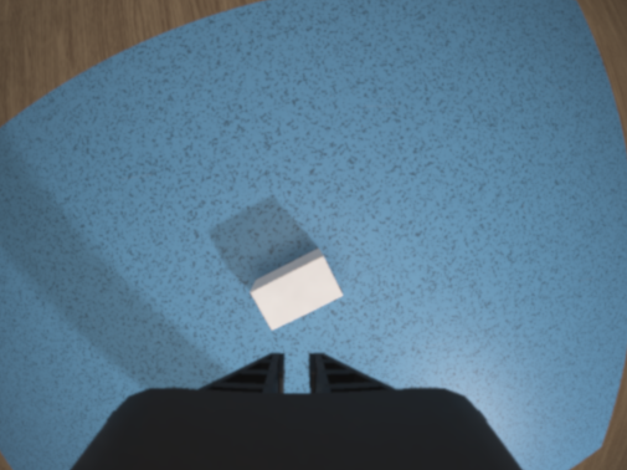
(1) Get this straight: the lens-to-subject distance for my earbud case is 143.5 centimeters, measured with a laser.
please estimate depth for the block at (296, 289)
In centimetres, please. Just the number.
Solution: 24.7
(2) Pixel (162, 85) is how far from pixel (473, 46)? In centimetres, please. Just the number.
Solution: 31.8
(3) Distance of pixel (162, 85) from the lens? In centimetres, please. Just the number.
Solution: 26.3
